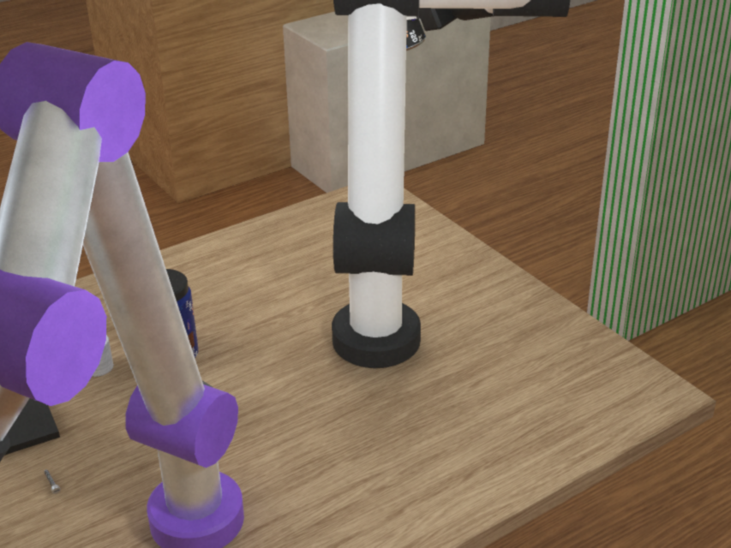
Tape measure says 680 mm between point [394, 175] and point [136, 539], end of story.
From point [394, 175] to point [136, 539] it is 680 mm.
